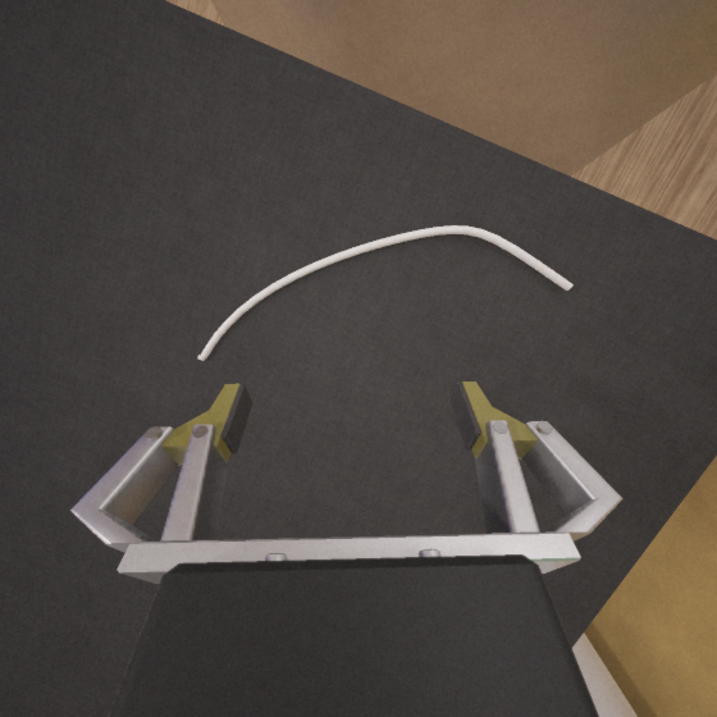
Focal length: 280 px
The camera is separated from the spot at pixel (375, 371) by 0.231 m.
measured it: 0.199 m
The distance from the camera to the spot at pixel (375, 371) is 0.199 m.
